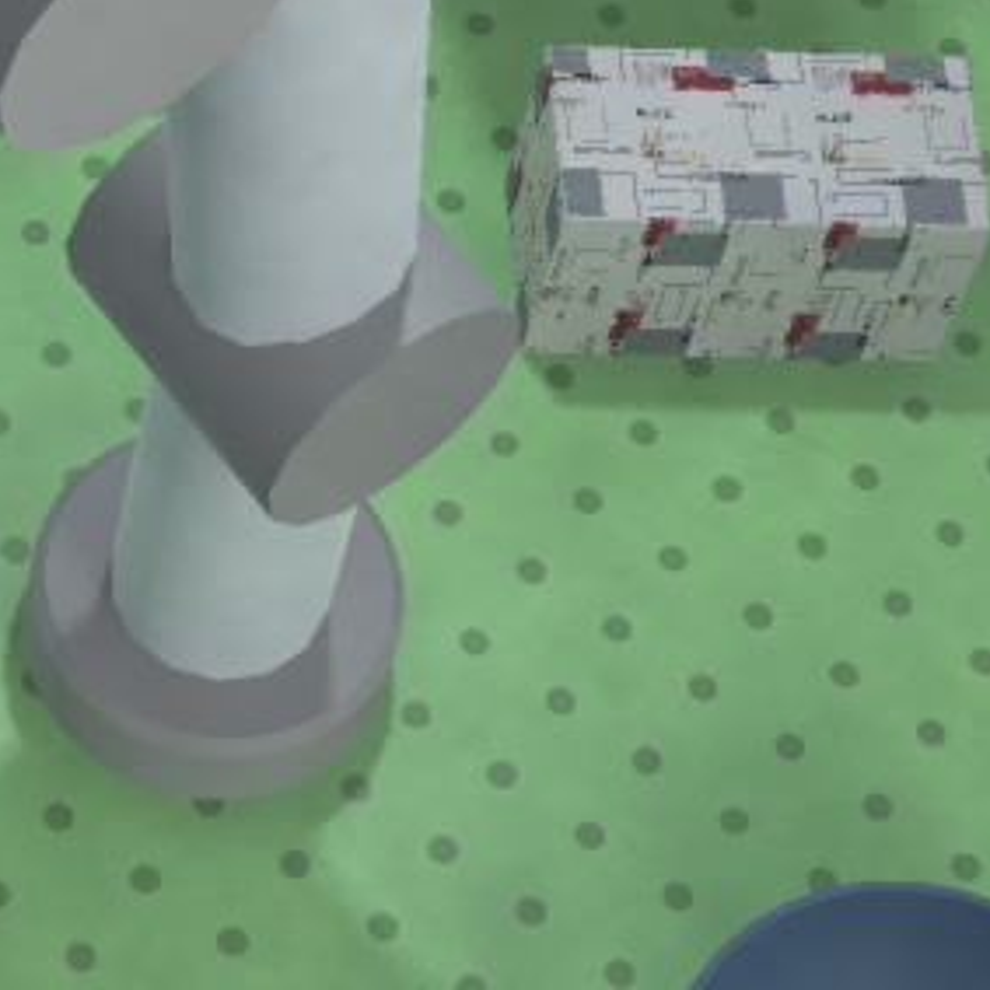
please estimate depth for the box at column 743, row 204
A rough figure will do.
155 centimetres
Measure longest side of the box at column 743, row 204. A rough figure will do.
15 centimetres
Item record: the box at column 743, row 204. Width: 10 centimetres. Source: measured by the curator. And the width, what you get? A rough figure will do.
10 centimetres
